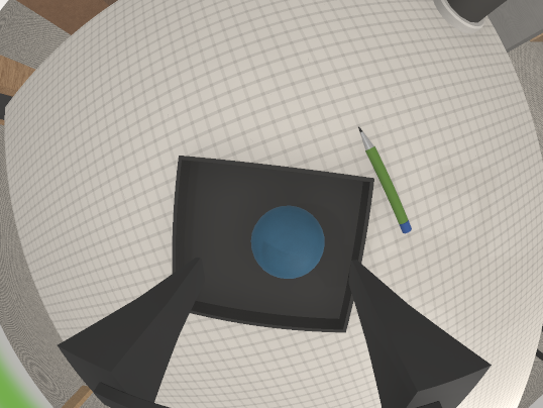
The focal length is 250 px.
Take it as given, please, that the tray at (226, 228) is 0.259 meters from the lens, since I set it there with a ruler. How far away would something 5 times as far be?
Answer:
1.295 meters.
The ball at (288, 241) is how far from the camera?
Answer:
Roughly 0.189 meters.
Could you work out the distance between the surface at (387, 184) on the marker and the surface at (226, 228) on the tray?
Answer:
Roughly 0.175 meters.
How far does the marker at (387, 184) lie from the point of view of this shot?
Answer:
Roughly 0.234 meters.
